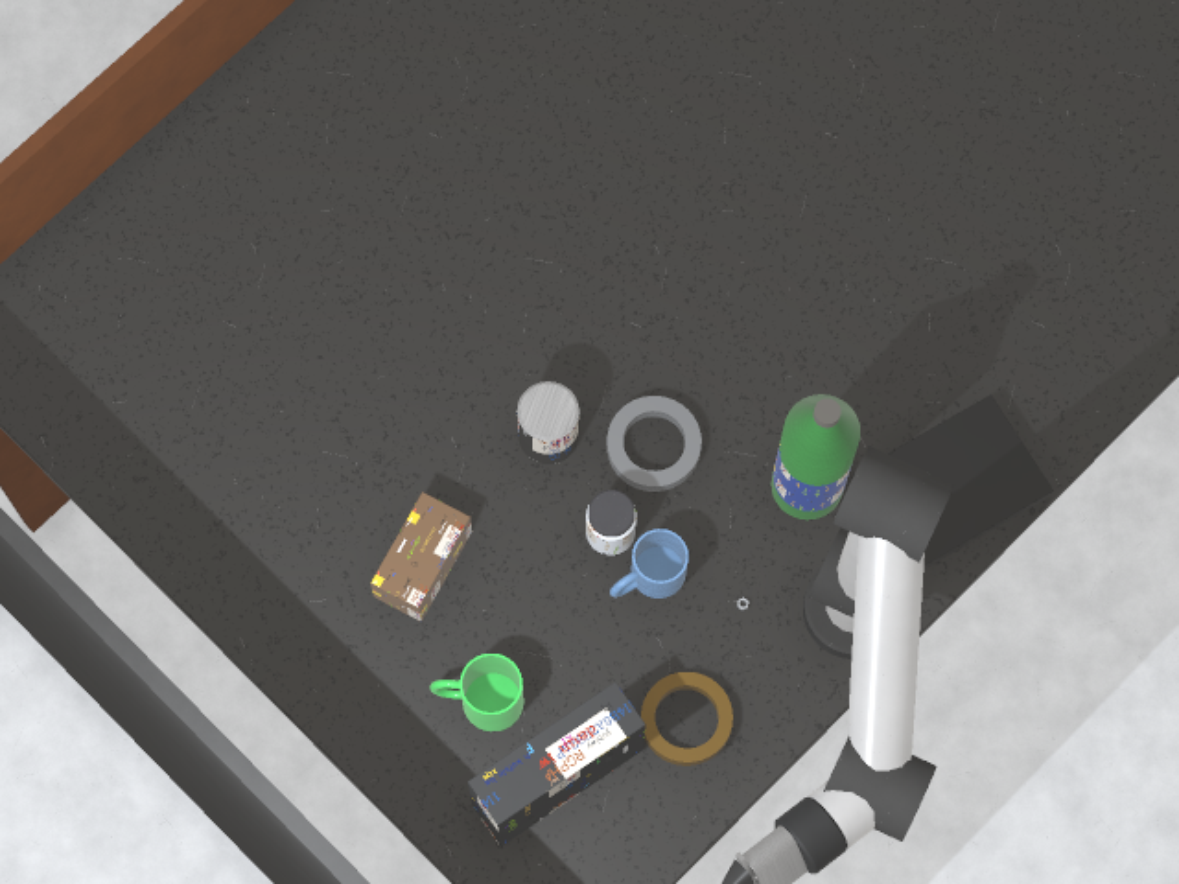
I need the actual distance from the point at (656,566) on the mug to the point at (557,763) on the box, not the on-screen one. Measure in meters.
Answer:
0.33 m
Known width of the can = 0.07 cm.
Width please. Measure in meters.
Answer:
It looks closer to 0.07 m, so I'd double-check that 0.07 cm.
